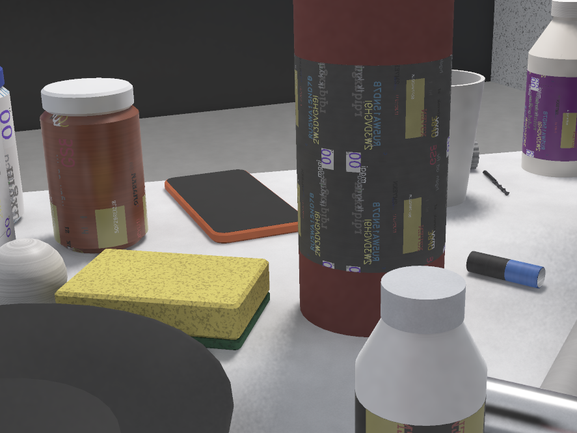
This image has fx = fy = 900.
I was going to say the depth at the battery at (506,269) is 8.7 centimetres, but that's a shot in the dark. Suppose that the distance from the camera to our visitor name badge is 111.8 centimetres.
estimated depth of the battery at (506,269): 57.5 centimetres.
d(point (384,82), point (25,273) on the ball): 23.3 centimetres.
